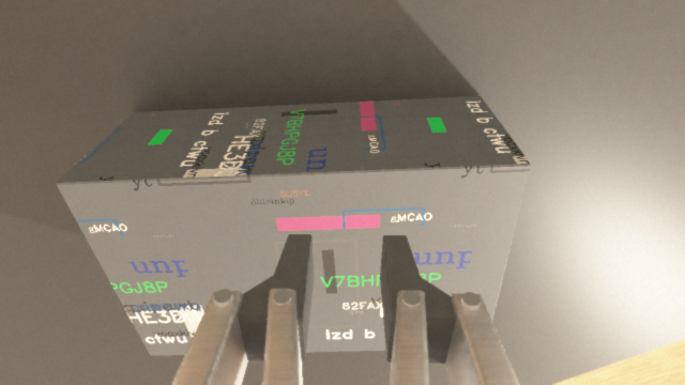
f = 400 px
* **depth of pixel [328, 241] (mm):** 232
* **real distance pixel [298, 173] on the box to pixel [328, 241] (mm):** 48
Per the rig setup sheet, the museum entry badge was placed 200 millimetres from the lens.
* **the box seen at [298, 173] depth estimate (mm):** 206
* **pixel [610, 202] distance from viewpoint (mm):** 330
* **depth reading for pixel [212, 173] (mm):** 211
